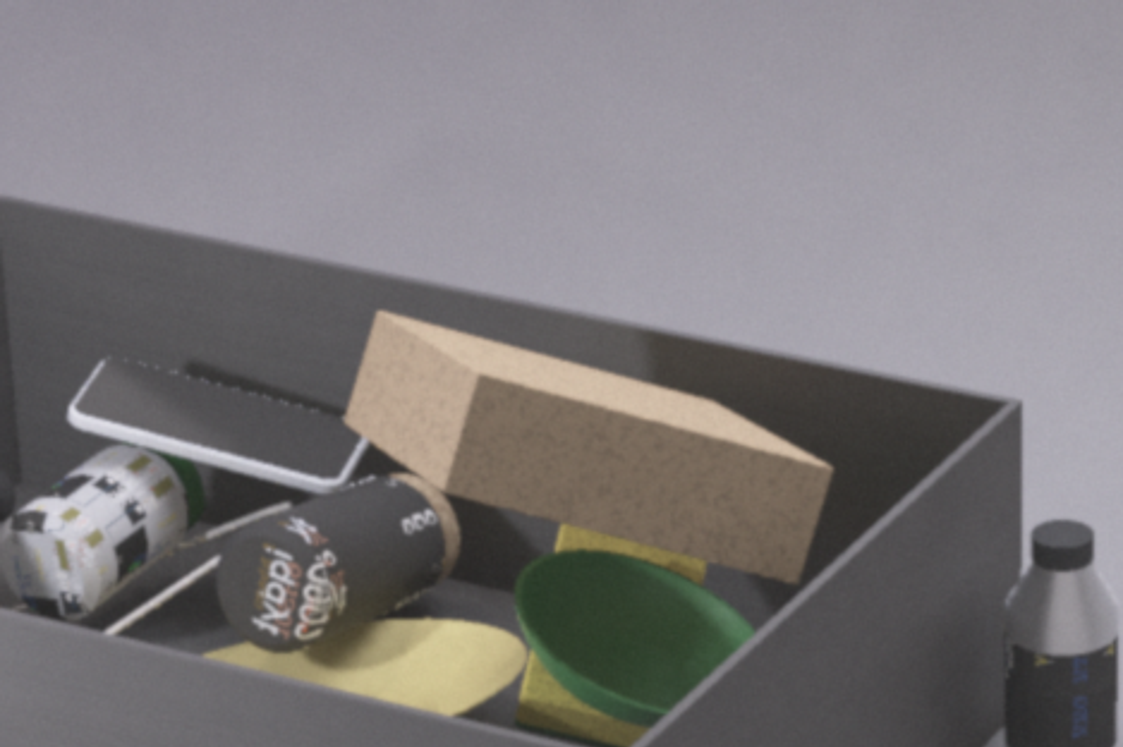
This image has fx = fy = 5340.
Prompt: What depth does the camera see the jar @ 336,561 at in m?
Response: 2.64 meters.

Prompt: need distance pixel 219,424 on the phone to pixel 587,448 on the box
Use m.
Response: 0.34 meters.

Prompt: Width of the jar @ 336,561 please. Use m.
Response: 0.06 meters.

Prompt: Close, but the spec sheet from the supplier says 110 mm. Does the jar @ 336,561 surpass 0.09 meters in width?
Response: Yes.

